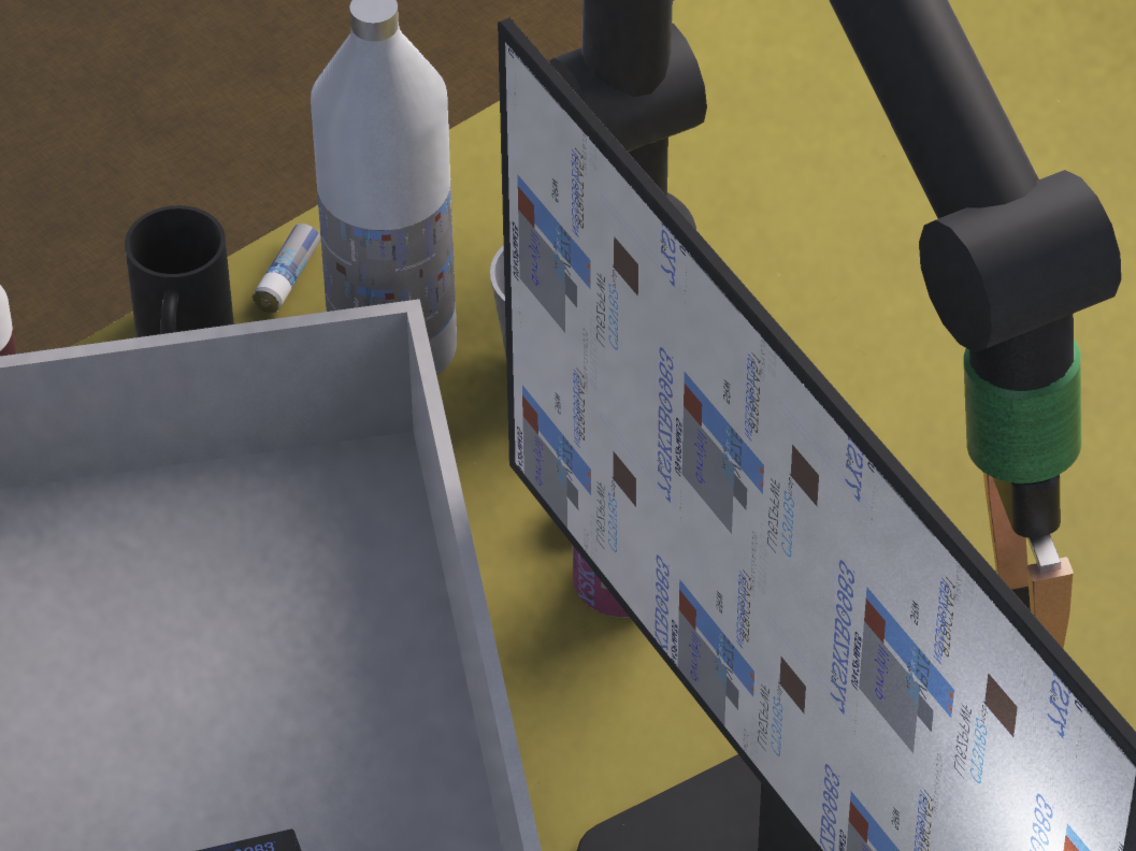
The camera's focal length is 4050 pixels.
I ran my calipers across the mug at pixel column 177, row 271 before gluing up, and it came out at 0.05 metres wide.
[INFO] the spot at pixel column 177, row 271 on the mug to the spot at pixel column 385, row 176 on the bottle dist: 0.19 metres
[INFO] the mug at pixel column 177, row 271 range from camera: 2.09 metres
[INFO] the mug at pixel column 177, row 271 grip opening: 0.05 metres
